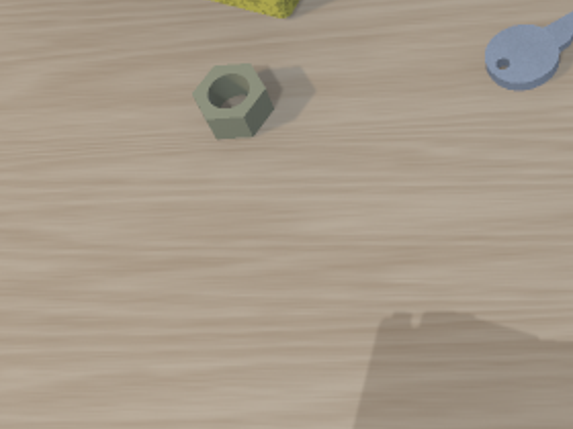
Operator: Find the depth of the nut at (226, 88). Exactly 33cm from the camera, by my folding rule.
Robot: 33cm
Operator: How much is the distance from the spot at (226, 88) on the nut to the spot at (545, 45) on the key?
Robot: 9.4cm
